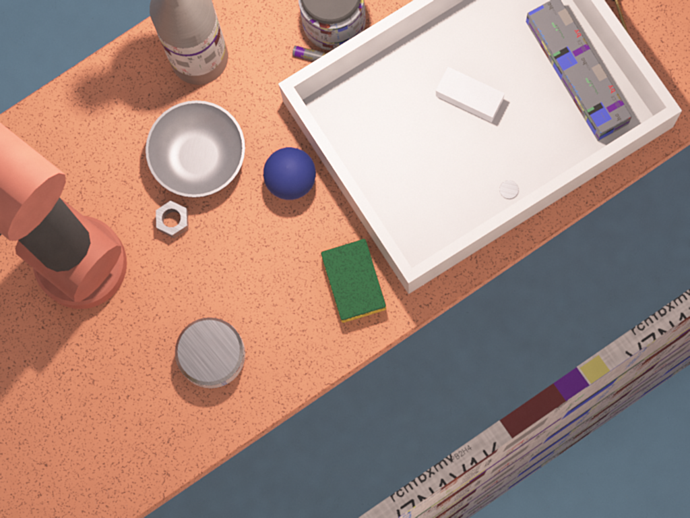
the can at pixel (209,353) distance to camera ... 2.18 m
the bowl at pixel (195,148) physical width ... 0.12 m
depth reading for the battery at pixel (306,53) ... 2.27 m
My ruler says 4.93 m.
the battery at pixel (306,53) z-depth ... 4.93 m
